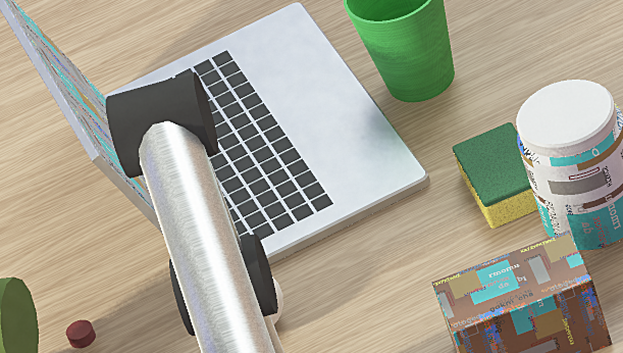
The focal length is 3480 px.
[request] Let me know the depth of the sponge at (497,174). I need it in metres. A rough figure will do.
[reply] approx. 3 m
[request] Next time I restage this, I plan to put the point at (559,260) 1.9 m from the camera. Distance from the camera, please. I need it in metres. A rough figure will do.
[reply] approx. 2.8 m
